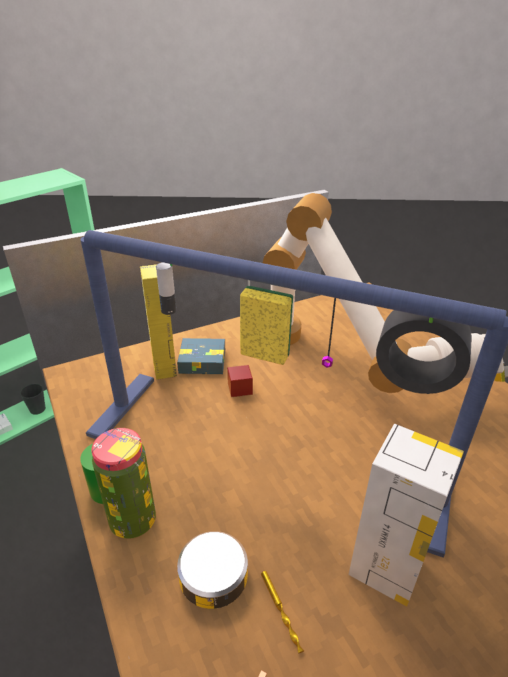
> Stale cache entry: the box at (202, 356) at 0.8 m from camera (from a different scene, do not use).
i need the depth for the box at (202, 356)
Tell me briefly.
The distance between the lens and the box at (202, 356) is 0.95 m.
